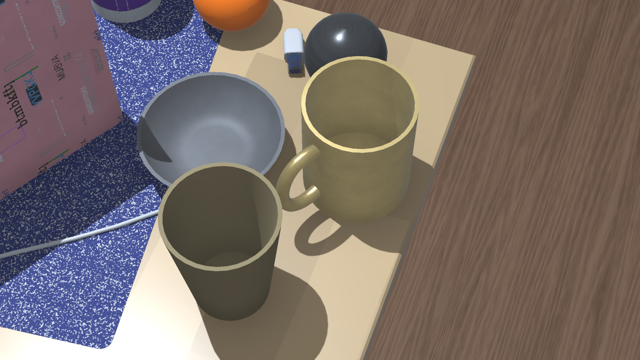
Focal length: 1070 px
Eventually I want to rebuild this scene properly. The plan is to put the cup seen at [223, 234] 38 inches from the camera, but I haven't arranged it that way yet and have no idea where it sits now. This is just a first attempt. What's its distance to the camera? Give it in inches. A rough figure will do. 30 inches.
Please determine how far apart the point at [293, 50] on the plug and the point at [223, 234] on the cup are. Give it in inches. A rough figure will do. 7 inches.
